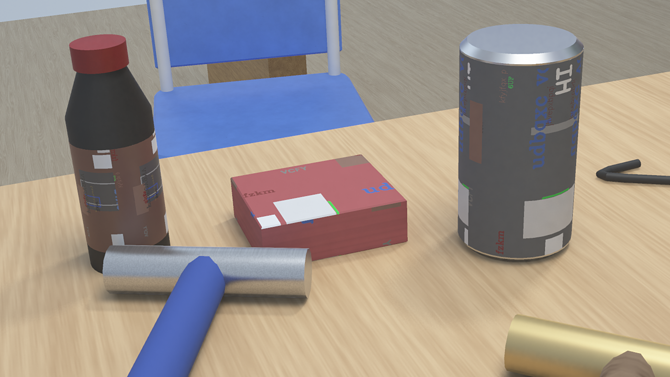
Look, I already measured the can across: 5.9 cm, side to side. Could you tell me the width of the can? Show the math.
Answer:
Actual size ≈ 5.9 cm (as stated)
There's nothing to calculate: the width is 5.9 cm.
